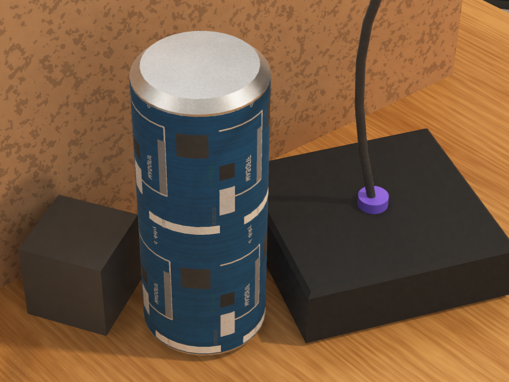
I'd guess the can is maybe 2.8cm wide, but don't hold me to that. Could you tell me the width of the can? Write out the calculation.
Depth ≈ 50.7 cm
Edge pixels: (136, 193), (267, 193)
Apparent size = 267 - 136 = 131 px
Focal length ≈ 1290 px
True size = depth × apparent size / focal length = 50.7 × 131 / 1290 = 5.1 cm
